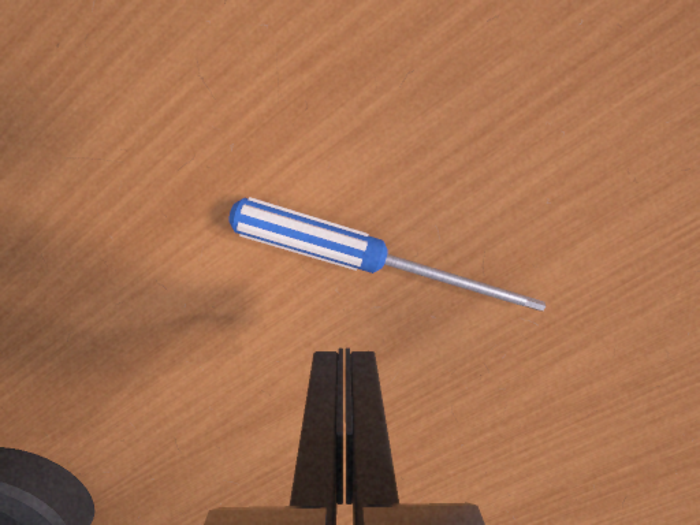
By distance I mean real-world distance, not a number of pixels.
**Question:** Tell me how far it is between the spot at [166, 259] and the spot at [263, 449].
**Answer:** 0.125 m

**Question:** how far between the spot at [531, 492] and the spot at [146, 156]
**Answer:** 0.286 m

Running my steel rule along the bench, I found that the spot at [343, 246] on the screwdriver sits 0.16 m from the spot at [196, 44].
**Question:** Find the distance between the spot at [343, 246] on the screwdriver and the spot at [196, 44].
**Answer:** 0.16 m

